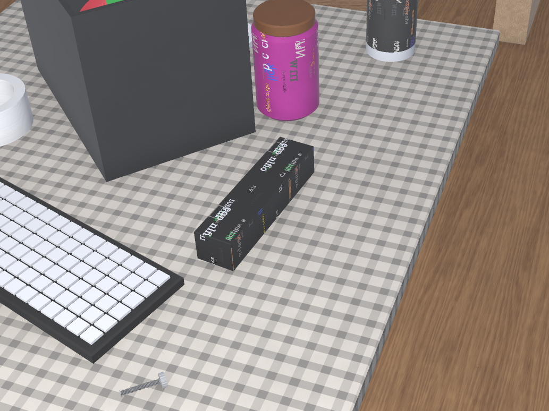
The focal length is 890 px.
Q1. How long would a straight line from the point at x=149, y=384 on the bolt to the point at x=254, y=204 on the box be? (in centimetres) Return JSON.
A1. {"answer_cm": 23.8}

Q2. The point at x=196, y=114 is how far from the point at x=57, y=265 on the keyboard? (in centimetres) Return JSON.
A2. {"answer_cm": 25.9}

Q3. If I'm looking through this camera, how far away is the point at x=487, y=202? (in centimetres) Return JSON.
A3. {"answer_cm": 224.5}

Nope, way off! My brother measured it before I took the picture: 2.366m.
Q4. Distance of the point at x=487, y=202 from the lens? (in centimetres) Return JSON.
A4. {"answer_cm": 236.6}

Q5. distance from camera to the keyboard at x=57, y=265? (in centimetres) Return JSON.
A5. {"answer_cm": 98.7}

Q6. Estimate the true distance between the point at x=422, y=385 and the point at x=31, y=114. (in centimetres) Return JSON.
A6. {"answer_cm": 107.7}

